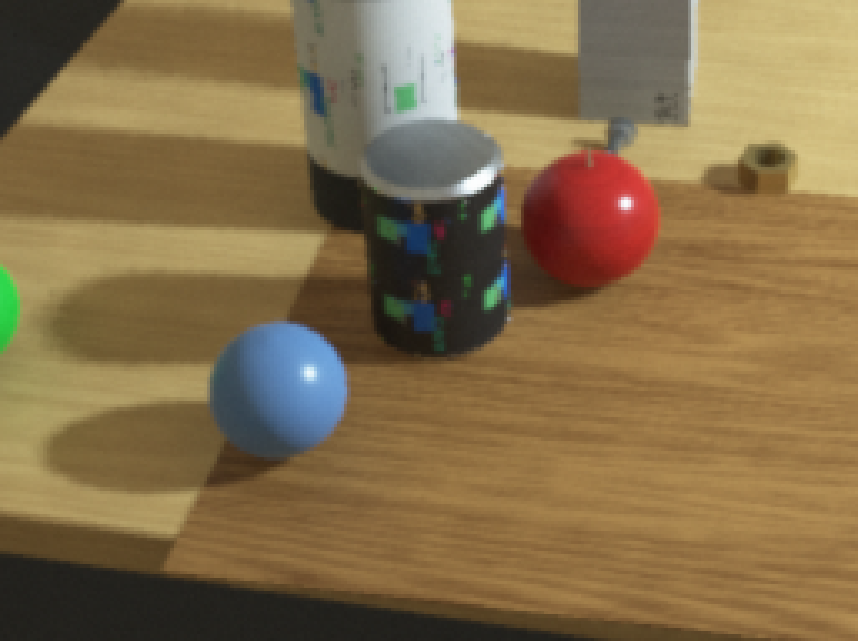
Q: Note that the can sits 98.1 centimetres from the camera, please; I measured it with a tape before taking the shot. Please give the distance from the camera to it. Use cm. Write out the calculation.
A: Distance = 98.1 cm (as stated)
So the depth is 98.1 cm.
